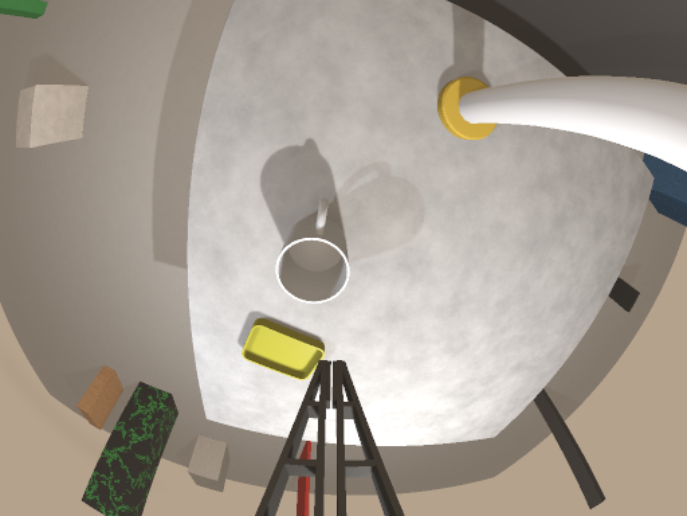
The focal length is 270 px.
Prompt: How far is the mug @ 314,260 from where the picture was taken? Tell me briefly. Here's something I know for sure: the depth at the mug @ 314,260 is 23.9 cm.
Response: 23.9 cm, as you mentioned.

